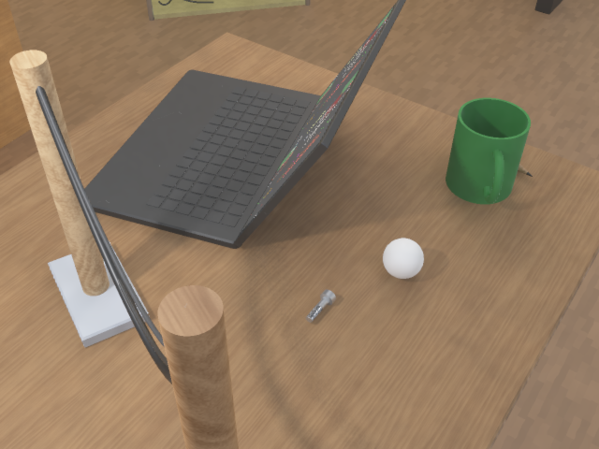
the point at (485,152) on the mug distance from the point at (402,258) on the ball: 0.166 m
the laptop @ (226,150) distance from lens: 0.881 m
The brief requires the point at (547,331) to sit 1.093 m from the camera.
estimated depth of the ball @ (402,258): 0.715 m
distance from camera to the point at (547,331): 0.695 m
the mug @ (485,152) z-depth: 0.779 m
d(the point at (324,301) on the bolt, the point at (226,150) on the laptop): 0.272 m
